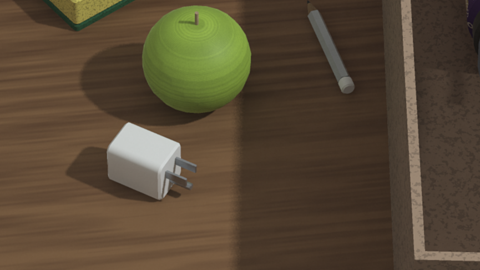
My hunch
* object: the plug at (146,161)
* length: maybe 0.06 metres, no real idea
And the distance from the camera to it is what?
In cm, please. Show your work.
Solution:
Actual size ≈ 5.4 cm
Endpoints: (109, 146), (186, 179)
Size in pixels = √((186 - 109)² + (179 - 146)²) = 84 px
Focal length ≈ 2050 px
Depth = focal length · actual size / size in pixels = 2050 · 5.4 / 84 = 131.8 cm
